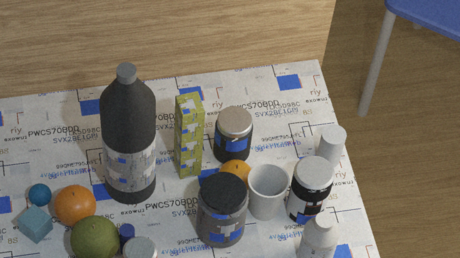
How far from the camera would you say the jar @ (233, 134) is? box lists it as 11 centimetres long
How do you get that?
Physical size ~ 11.0 cm (given)
Edges: (231, 159), (235, 106)
Size in the image = sqrt((235 - 231)**2 + (159 - 106)**2) = 53 px
Focal length ~ 1020 px
Depth = focal length * physical size / size in the image = 1020 * 11.0 / 53 = 211.7 cm
